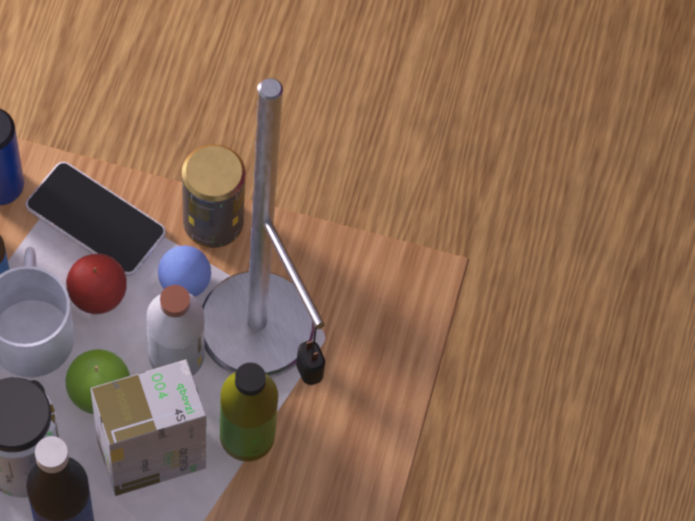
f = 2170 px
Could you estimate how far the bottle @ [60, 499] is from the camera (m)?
roughly 2.06 m

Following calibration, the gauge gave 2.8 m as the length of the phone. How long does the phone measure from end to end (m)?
2.8 m can't be right. It looks like about 0.15 m.

